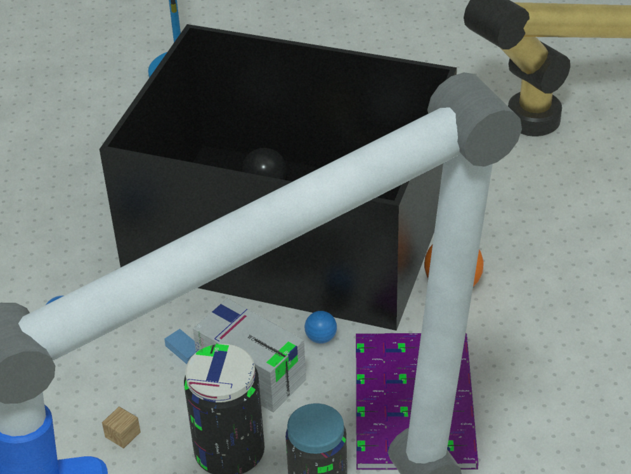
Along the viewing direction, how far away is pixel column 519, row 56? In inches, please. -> around 75.6 inches
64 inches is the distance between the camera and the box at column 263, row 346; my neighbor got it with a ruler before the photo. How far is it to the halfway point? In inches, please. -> 32 inches
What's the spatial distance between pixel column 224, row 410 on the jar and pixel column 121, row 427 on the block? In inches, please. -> around 6.9 inches
